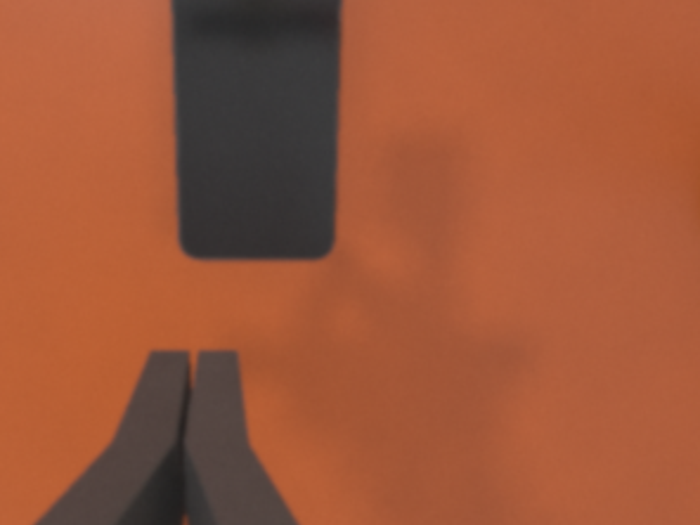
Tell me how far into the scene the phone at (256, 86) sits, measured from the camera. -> 0.363 m
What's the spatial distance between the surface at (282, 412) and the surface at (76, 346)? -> 0.109 m
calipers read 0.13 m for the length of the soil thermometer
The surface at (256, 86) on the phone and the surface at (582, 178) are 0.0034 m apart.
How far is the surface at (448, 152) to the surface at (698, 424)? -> 0.199 m
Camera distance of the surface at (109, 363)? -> 0.416 m
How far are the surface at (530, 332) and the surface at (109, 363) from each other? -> 0.209 m
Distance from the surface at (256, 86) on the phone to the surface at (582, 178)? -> That 0.0034 m doesn't fit this picture. I'd estimate 0.159 m.
